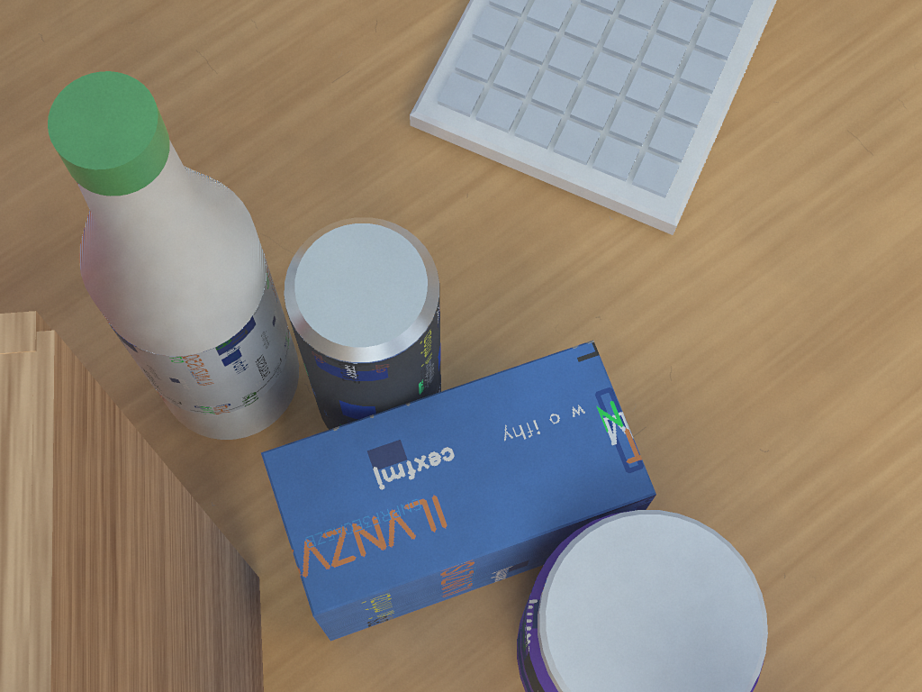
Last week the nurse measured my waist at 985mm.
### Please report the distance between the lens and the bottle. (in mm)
428mm

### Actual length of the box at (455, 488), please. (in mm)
130mm

